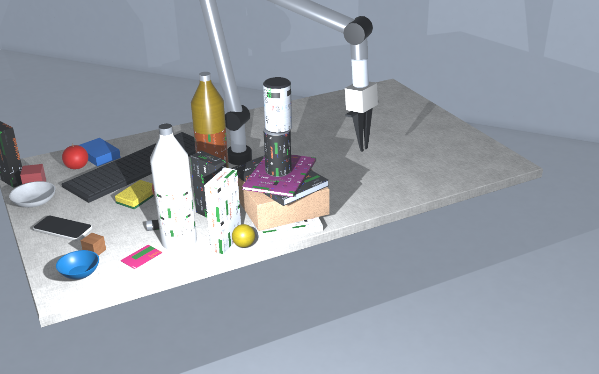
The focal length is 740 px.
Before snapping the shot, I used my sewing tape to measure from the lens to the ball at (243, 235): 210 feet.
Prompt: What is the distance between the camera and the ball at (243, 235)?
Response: 210 feet can't be right. It looks like about 5.8 feet.

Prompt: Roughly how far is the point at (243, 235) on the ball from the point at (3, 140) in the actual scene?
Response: about 2.5 feet

